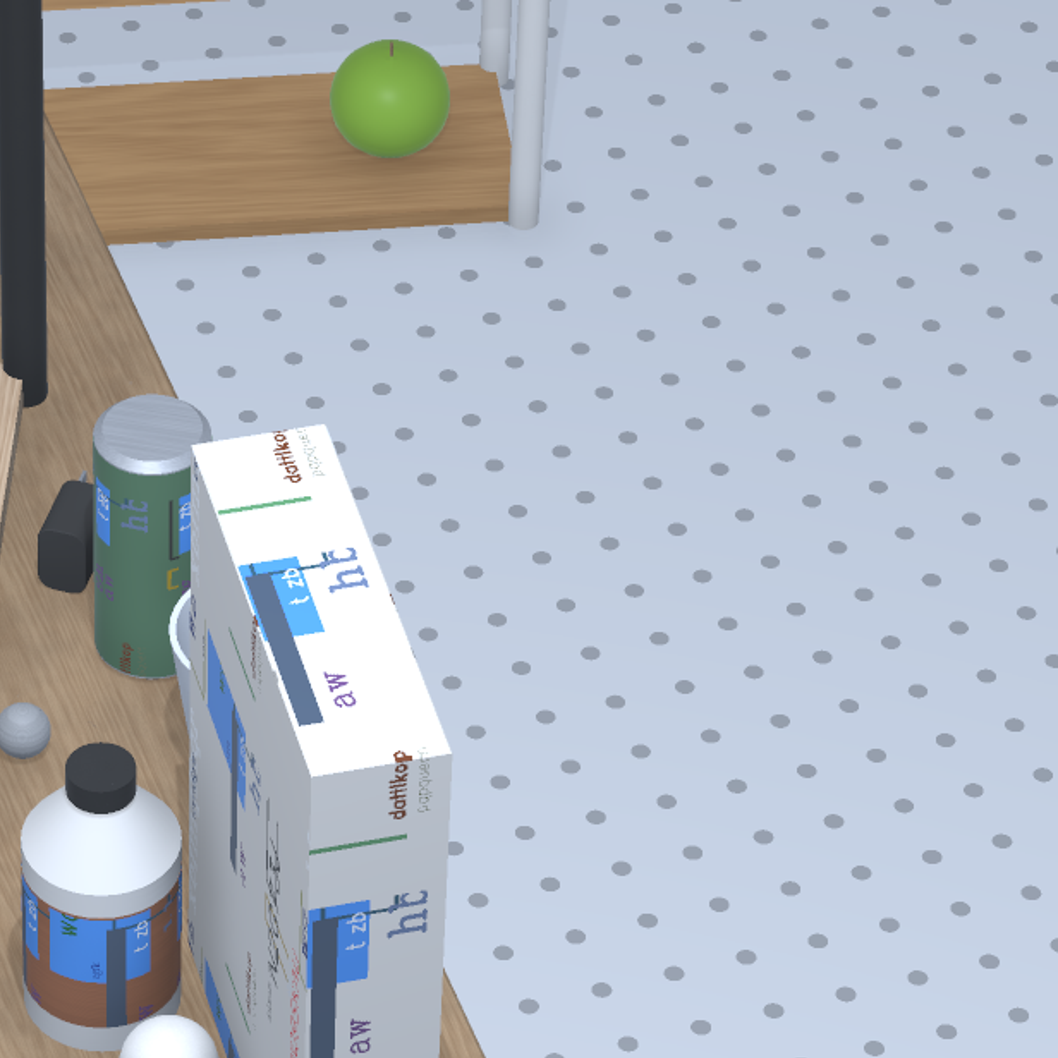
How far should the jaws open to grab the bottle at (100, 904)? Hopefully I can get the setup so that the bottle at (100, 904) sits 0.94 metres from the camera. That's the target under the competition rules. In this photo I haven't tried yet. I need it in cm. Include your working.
Depth ≈ 283.2 cm
Endpoints: (23, 896), (181, 896)
Span in the image = 181 - 23 = 158 px
Focal length ≈ 6650 px
Actual span = depth * span in the image / focal length = 283.2 * 158 / 6650 = 6.7 cm
